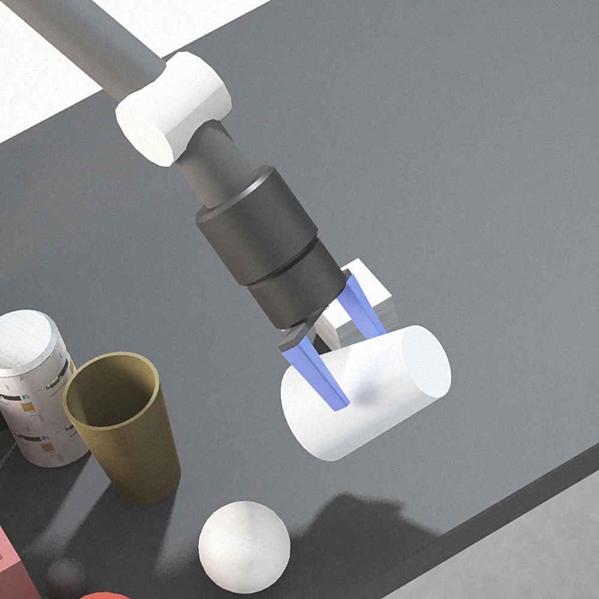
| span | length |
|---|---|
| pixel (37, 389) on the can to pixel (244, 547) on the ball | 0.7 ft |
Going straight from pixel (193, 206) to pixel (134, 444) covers 1.1 ft.
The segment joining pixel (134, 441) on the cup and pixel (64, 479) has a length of 0.4 ft.
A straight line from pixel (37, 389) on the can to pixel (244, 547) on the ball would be 0.7 ft long.
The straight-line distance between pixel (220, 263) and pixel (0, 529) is 1.2 ft.
